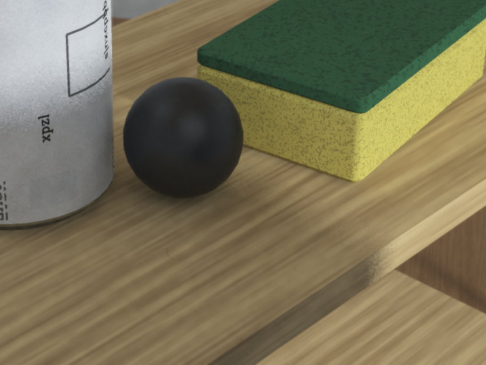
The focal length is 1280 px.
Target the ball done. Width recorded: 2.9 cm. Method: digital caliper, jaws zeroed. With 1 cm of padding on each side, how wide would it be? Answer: 4.9 cm
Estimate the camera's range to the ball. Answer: 30.2 cm
